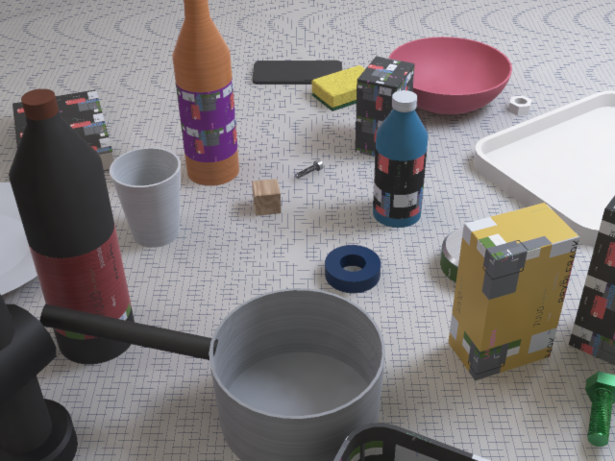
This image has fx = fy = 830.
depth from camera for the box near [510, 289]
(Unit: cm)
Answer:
81.6 cm or so.
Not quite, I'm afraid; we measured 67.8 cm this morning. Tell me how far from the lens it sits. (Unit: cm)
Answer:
Based on your figure, 67.8 cm.
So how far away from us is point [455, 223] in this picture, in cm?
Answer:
Depth: 91.5 cm.
